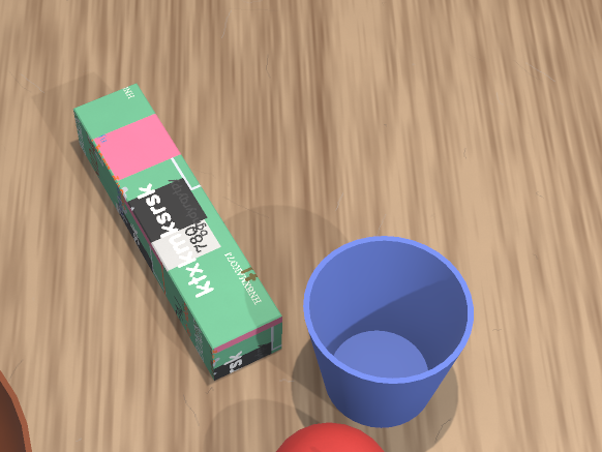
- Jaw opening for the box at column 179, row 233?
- approximately 4.9 cm
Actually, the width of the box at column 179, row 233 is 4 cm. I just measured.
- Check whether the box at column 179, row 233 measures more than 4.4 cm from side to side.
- no
